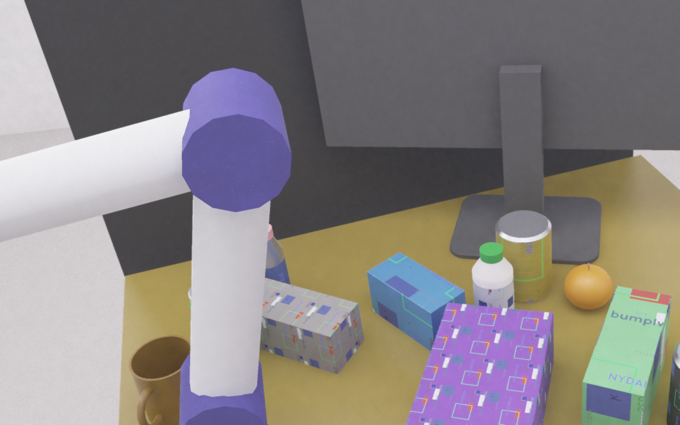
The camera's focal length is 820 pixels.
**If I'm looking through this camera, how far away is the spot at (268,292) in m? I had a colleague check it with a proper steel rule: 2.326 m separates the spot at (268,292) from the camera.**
2.326

